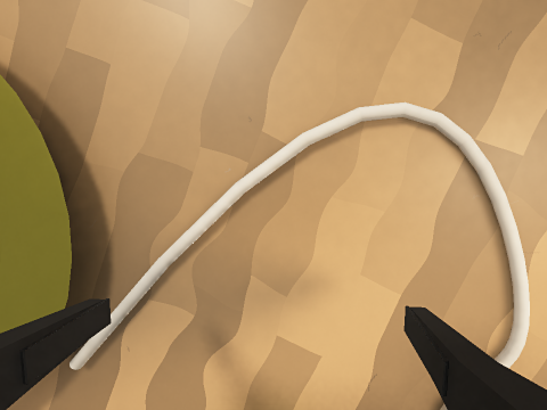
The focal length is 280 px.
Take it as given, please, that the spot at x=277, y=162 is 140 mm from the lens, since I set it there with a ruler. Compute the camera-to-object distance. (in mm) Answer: 140 mm
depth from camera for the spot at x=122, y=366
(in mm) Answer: around 174 mm
